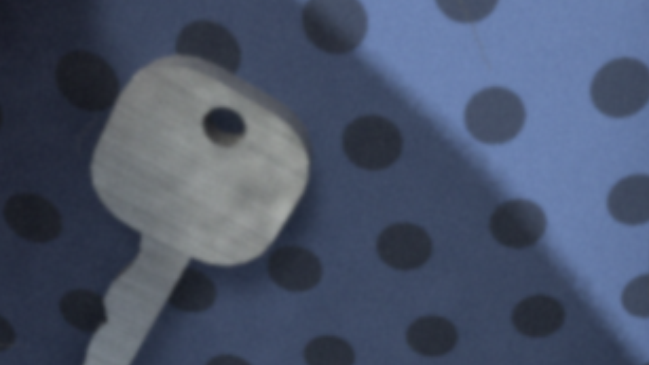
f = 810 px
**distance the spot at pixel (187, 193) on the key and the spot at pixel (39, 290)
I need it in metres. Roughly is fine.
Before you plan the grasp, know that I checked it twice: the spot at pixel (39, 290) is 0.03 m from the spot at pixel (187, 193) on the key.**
0.03 m, as you mentioned.

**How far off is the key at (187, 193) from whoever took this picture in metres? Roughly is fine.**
Depth: 0.1 m.

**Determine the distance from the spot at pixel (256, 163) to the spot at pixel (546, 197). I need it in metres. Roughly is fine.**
Straight line: 0.04 m.

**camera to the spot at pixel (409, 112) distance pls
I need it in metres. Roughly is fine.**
0.1 m from the camera.

